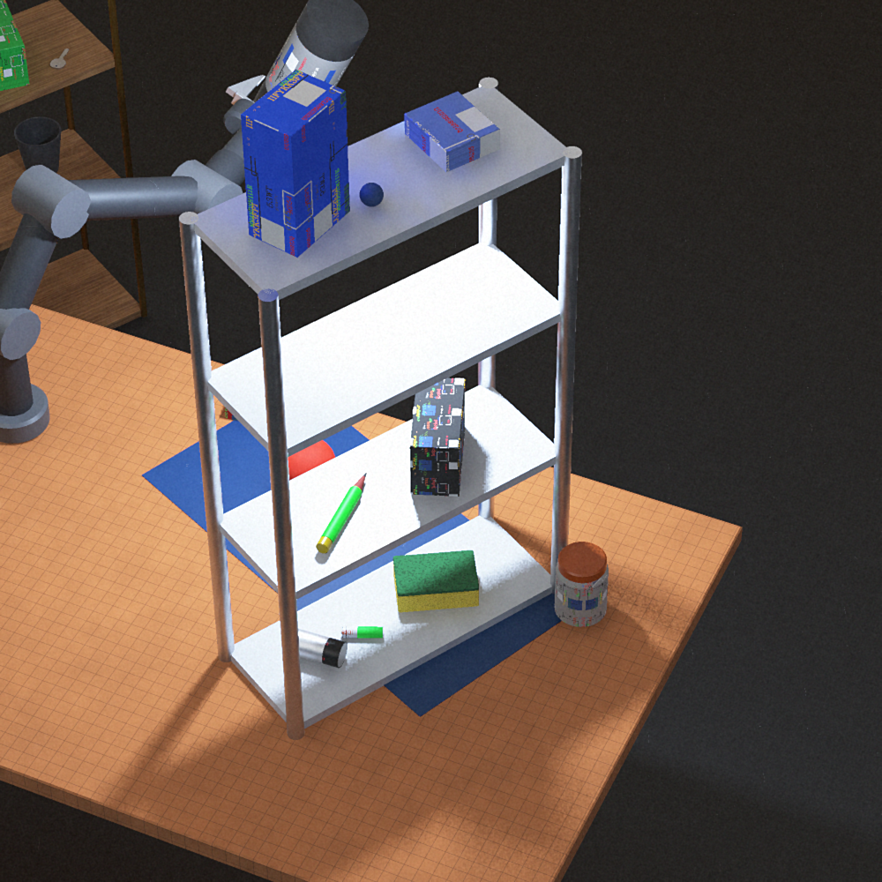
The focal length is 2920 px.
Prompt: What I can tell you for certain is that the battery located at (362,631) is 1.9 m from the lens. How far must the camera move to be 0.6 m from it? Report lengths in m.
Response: 1.3

